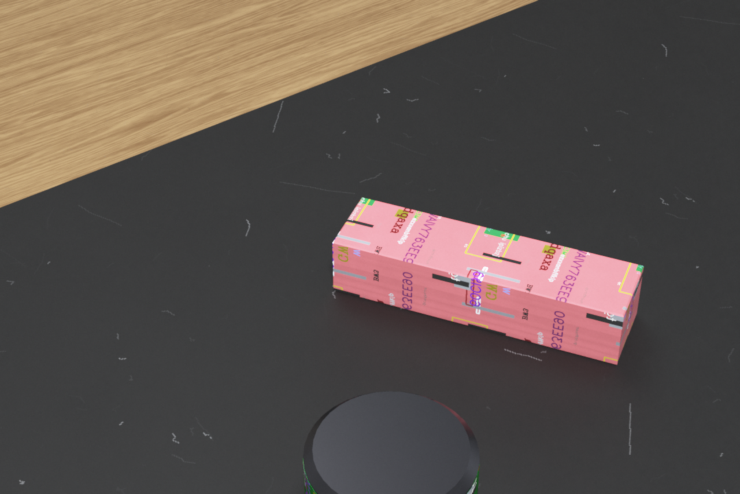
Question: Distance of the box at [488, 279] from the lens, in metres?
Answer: 0.816 meters.

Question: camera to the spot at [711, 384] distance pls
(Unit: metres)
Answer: 0.806 meters.

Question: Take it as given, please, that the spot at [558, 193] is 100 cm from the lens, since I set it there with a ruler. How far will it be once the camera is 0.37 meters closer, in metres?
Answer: 0.63 meters.

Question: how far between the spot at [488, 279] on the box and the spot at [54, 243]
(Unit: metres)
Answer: 0.287 meters.

